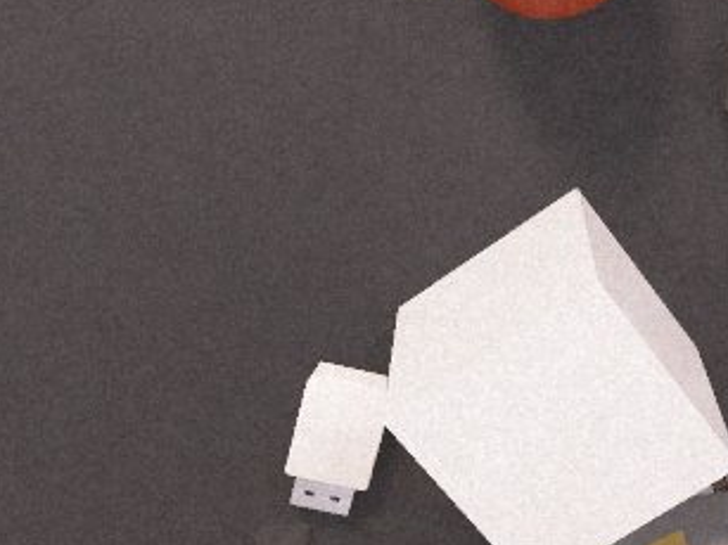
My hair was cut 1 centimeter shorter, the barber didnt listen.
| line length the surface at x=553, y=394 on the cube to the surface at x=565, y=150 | 6 centimeters |
